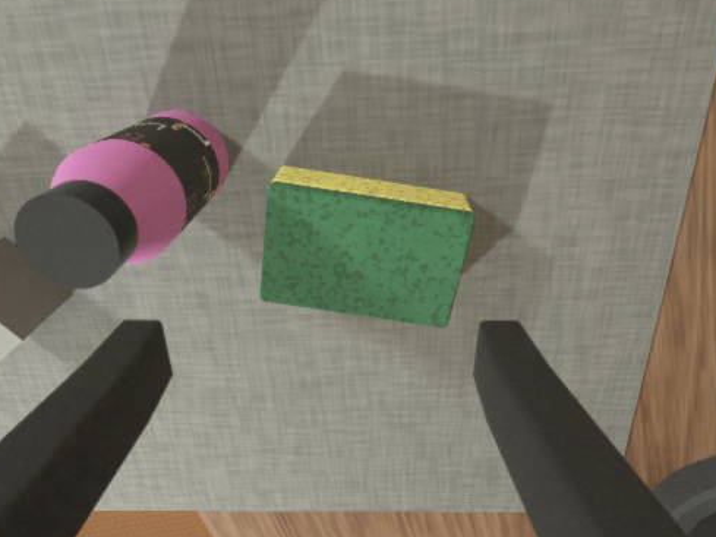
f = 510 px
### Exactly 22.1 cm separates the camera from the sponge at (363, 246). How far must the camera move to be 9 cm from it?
13.1 cm.

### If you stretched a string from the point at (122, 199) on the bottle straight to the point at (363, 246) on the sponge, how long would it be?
9.9 cm.

